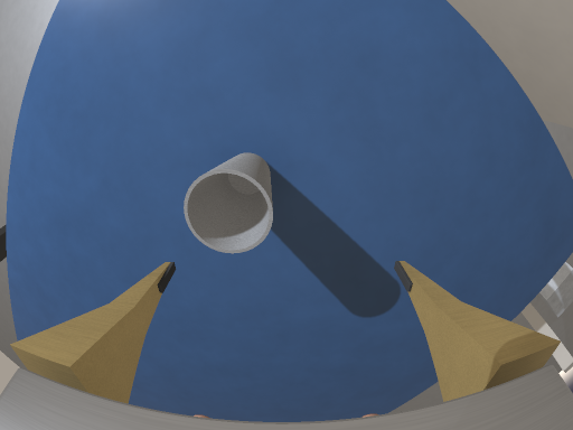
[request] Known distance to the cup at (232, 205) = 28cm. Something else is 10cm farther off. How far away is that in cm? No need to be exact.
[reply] 38cm
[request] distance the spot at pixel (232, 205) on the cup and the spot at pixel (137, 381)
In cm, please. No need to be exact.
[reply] 51cm
